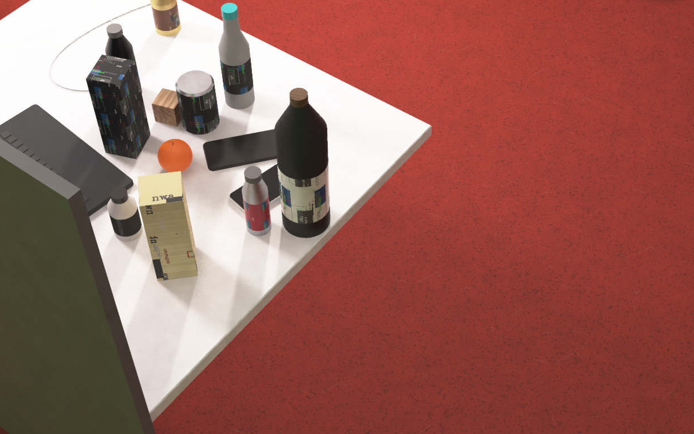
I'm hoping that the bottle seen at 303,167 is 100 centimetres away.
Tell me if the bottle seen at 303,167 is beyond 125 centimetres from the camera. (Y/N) Y.
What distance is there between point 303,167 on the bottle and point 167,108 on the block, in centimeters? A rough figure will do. 43 centimetres.
